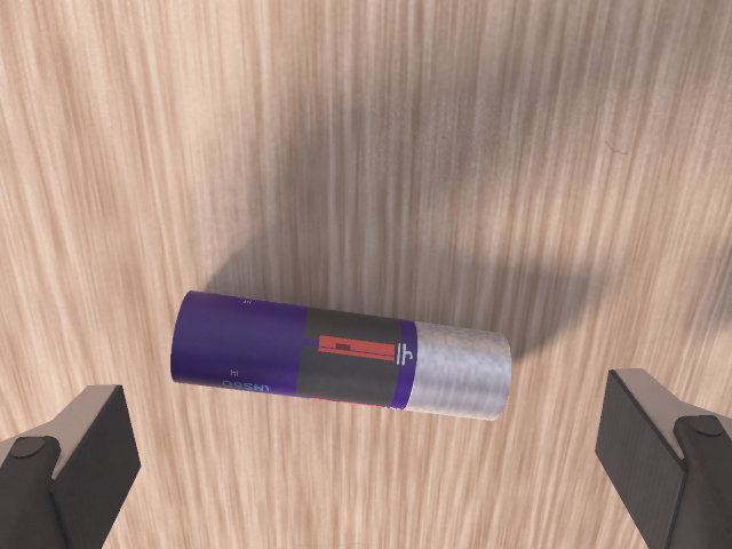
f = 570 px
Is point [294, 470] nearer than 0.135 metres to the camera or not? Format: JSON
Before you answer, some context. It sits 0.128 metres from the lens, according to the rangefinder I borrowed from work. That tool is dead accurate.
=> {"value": true}
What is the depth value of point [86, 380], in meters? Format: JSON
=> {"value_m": 0.116}
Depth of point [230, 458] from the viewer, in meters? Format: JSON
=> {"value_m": 0.126}
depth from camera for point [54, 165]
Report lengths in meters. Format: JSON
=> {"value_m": 0.098}
